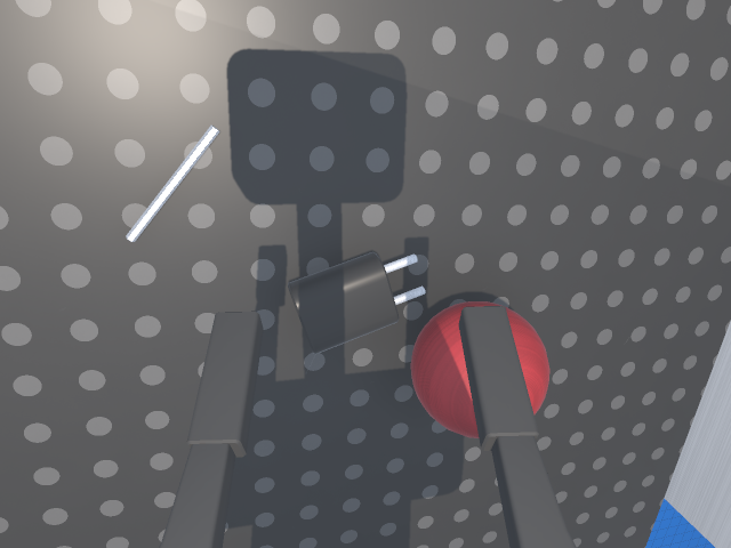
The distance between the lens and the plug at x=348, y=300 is 23.4 centimetres.
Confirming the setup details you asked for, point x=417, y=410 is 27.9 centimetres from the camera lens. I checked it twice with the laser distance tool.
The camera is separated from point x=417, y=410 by 27.9 centimetres.
